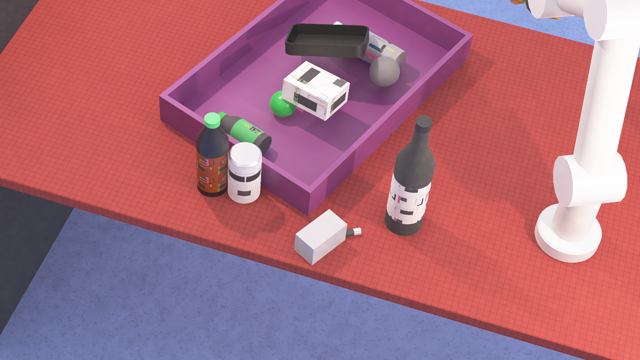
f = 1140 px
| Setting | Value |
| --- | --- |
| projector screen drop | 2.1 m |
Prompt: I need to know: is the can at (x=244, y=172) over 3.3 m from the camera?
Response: no

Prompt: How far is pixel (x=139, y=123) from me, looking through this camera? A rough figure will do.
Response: 2.4 m

